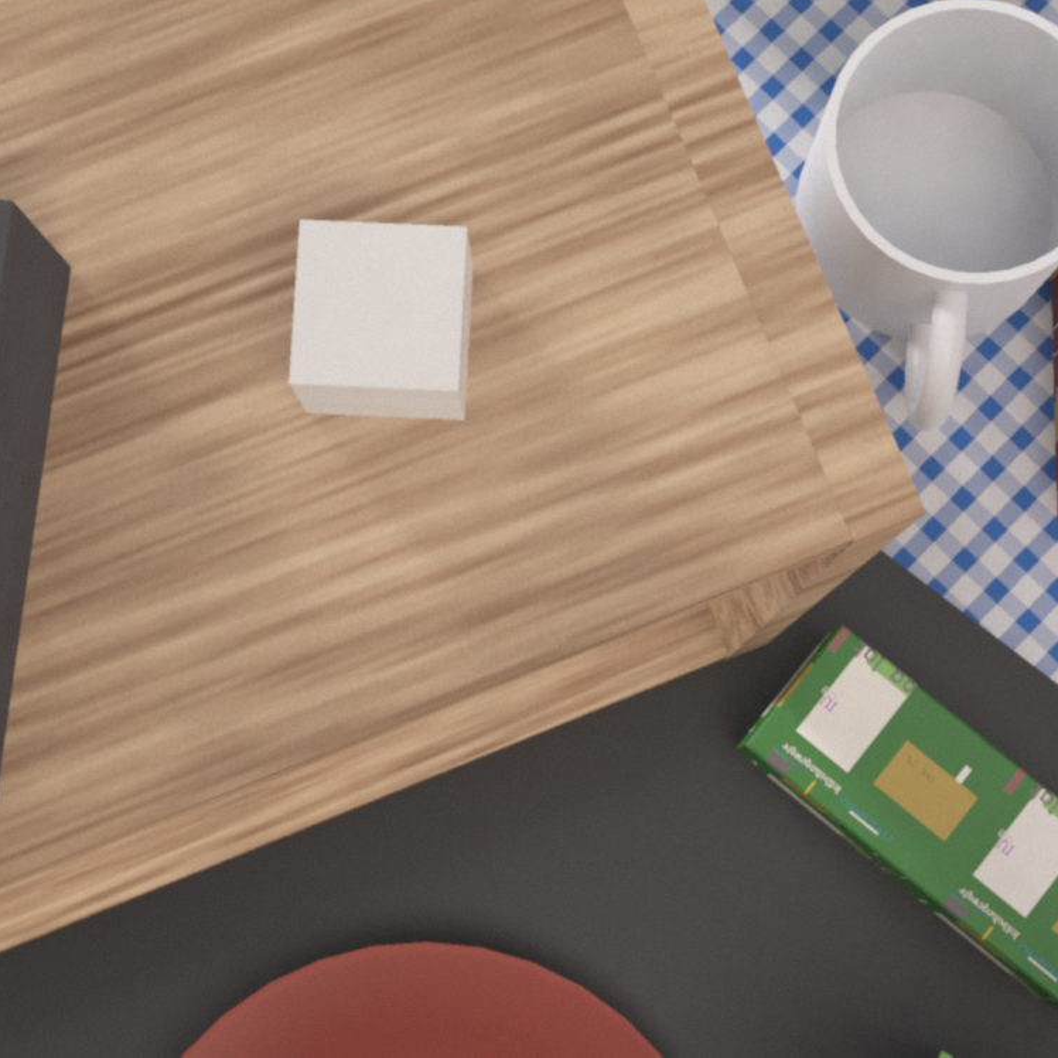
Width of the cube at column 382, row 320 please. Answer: Approximately 2.9 cm
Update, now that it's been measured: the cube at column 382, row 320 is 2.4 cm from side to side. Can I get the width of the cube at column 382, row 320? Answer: 2.4 cm
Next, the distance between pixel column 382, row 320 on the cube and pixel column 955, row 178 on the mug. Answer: Approximately 32.1 cm
